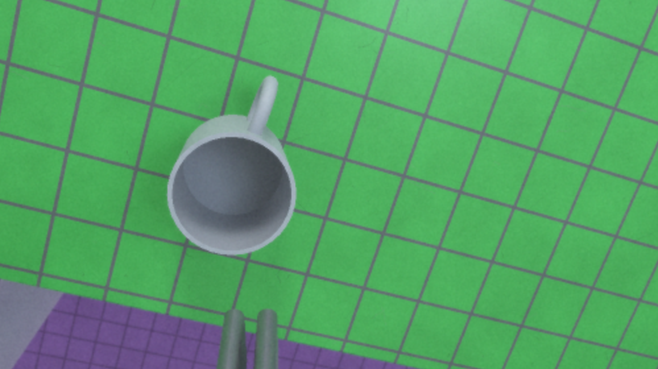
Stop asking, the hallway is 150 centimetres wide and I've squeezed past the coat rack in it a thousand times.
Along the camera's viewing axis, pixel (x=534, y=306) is 49.8 centimetres out.
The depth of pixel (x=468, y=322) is 49.1 centimetres.
